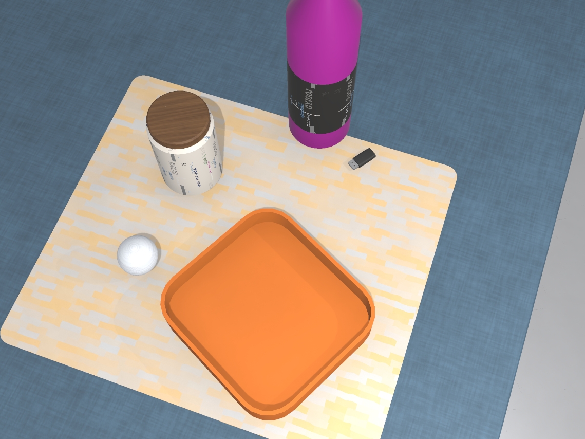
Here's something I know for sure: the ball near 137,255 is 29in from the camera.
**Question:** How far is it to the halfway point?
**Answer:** 14.5in

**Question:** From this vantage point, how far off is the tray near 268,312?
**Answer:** 29.5in

